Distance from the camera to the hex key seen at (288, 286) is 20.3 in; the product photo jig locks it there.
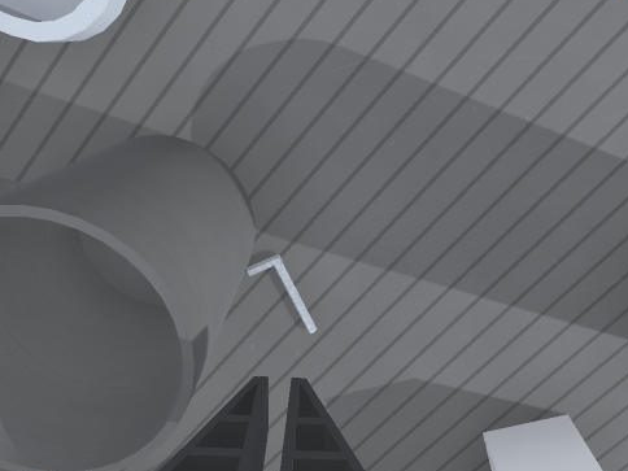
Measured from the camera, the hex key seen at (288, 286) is 20.3 in away.
